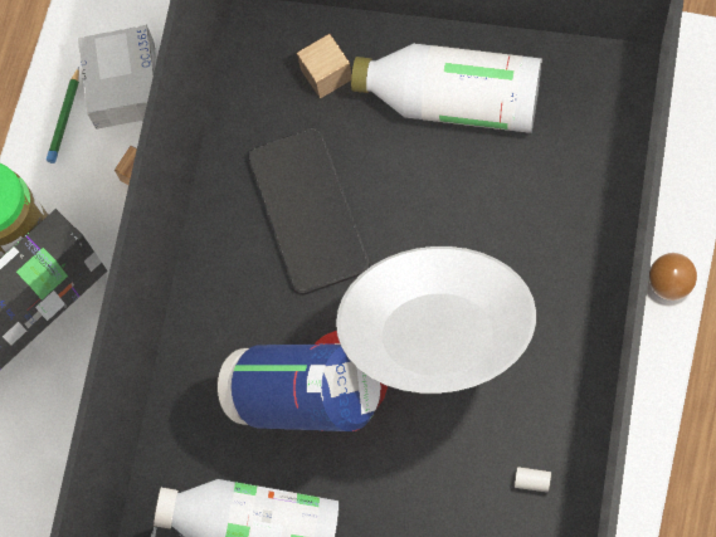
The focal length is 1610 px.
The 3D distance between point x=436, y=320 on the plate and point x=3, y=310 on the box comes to 0.35 metres.
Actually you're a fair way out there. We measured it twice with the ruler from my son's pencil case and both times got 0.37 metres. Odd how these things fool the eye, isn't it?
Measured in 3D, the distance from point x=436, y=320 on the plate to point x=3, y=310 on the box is 0.37 metres.
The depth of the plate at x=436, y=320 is 1.3 metres.
